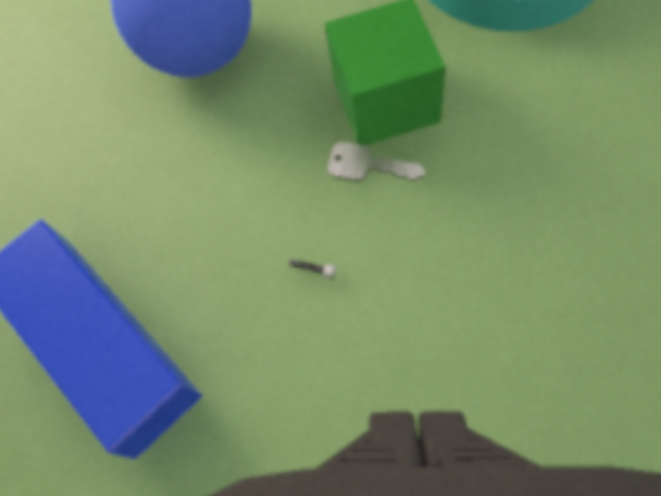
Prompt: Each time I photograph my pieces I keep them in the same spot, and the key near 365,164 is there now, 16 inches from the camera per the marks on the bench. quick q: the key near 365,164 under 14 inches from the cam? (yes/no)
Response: No

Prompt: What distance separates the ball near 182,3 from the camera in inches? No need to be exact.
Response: Approx. 15 inches

